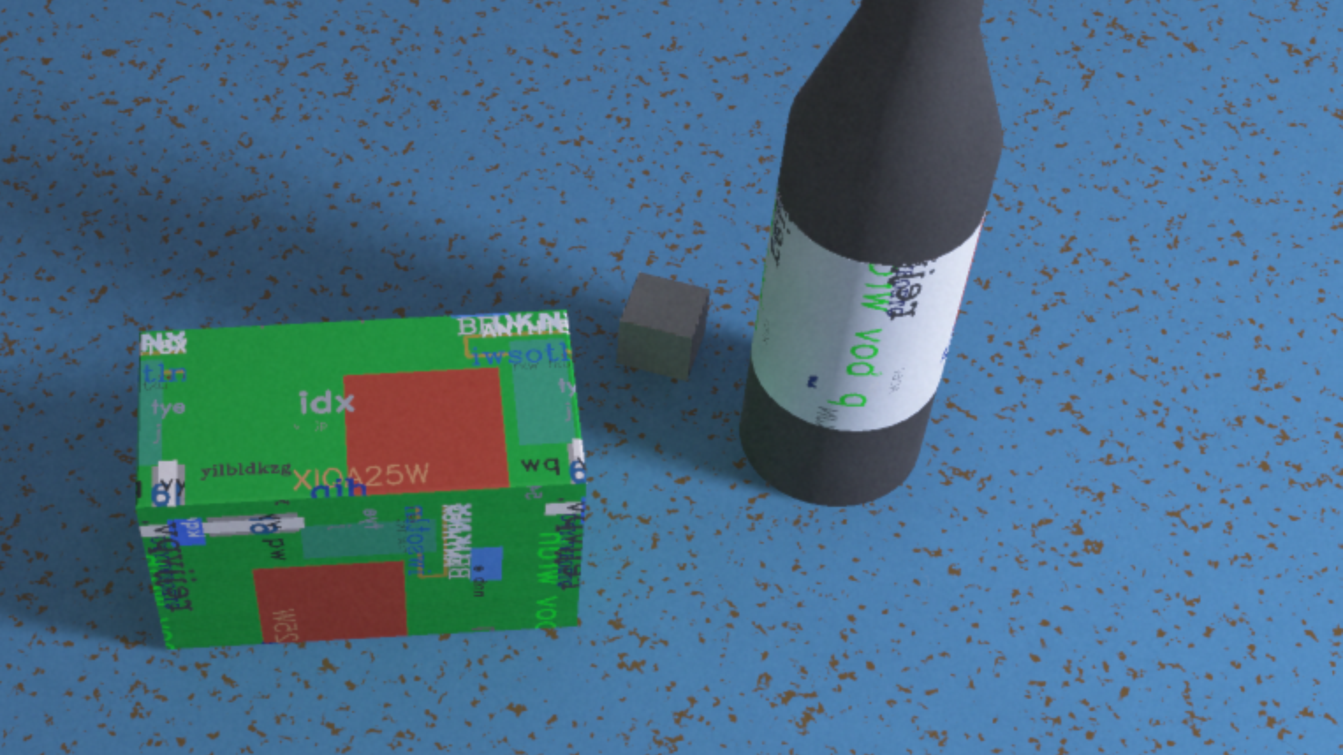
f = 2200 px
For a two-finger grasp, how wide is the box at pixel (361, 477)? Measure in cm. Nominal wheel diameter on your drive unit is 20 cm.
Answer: Around 12.7 cm.
